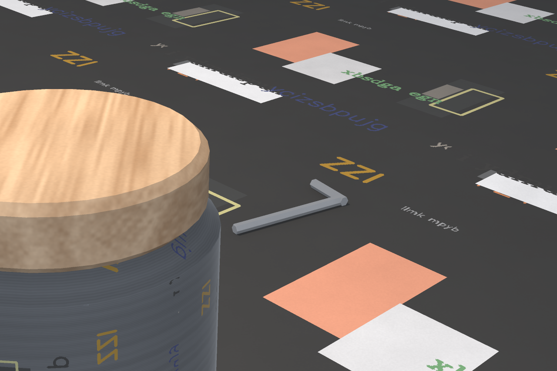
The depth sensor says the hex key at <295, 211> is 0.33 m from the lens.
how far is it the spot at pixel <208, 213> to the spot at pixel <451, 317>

0.128 m

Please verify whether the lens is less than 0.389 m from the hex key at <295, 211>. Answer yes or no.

Yes

